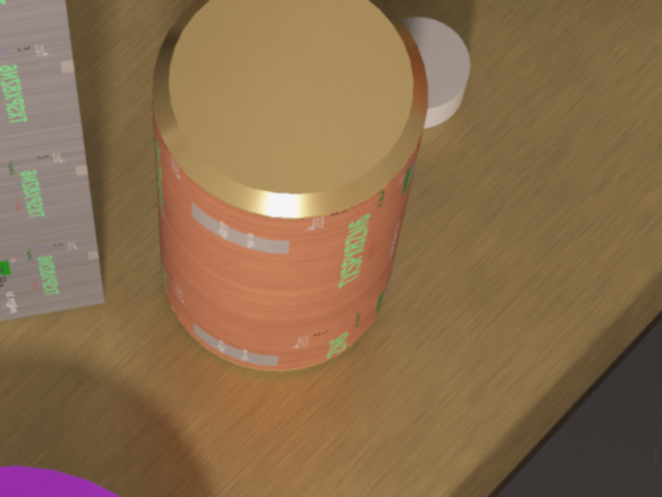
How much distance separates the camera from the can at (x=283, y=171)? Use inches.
19.5 inches
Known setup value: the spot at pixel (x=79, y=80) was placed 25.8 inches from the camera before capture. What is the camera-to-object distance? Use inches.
25.8 inches
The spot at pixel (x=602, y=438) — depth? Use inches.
24 inches
